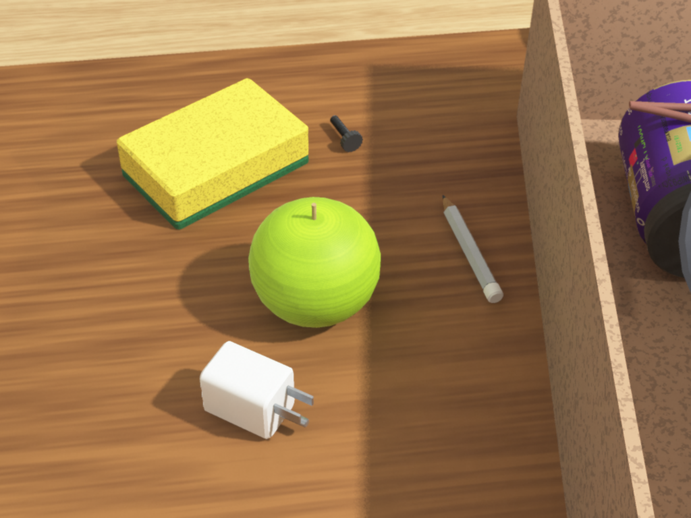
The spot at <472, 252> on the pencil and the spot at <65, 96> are 0.3 m apart.
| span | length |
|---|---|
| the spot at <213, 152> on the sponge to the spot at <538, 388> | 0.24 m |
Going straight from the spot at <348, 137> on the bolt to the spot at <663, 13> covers 0.21 m.
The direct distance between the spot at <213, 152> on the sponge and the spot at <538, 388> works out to 0.24 m.
